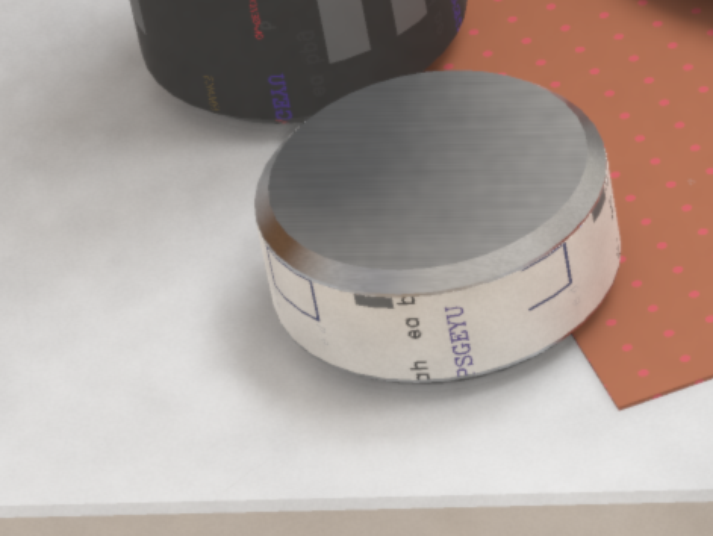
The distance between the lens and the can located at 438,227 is 126 centimetres.
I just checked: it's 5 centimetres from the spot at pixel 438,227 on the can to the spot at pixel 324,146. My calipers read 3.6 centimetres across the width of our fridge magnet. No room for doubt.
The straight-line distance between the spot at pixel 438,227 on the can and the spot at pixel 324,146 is 5 centimetres.
